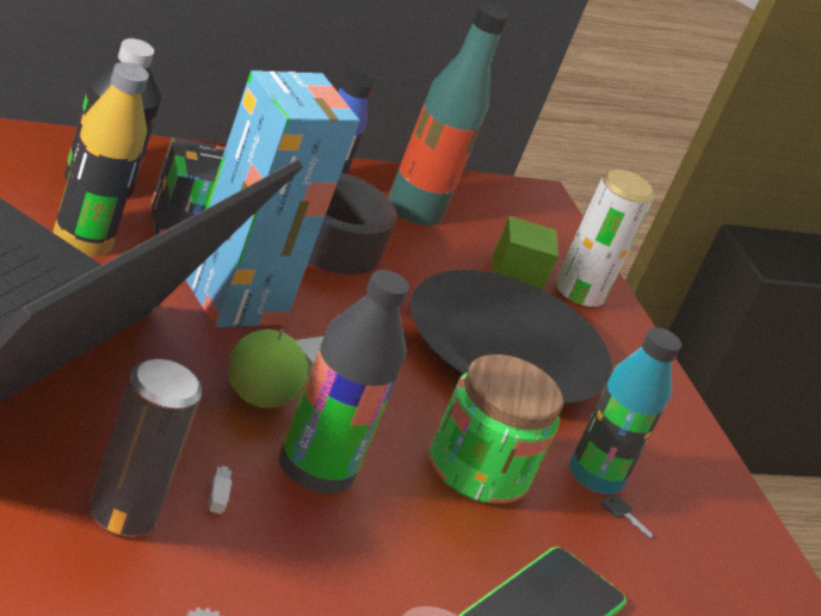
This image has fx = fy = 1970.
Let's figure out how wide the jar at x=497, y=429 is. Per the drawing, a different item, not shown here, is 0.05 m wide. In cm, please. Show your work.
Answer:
Depth ≈ 161.1 cm
Opposite edges: (448, 406), (545, 452)
Apparent size = √((545 − 448)² + (452 − 406)²) = 107 px
True size = depth × apparent size / focal length = 161.1 × 107 / 1970 = 8.8 cm
